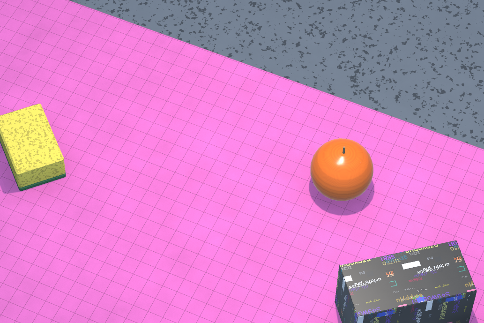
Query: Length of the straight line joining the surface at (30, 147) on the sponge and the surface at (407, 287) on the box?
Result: about 0.46 m
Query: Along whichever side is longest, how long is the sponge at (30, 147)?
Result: about 0.09 m
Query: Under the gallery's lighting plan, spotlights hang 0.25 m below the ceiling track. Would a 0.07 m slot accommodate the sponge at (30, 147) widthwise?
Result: yes
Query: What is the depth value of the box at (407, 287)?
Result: about 1.69 m
